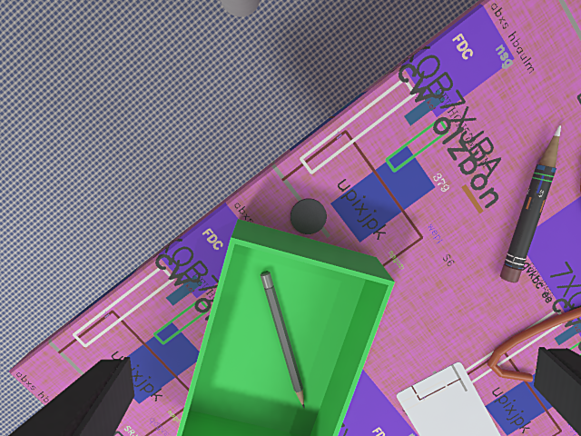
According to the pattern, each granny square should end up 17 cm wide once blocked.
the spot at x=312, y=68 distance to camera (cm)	95.3
